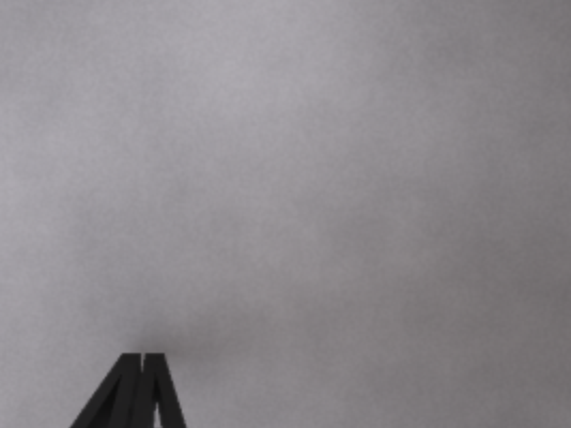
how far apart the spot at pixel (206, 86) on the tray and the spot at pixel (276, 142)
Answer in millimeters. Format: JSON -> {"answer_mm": 16}
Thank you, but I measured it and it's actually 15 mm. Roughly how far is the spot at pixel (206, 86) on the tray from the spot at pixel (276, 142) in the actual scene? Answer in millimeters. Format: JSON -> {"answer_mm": 15}
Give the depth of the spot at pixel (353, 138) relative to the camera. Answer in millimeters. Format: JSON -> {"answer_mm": 112}
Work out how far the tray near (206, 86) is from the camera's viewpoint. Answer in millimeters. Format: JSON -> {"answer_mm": 106}
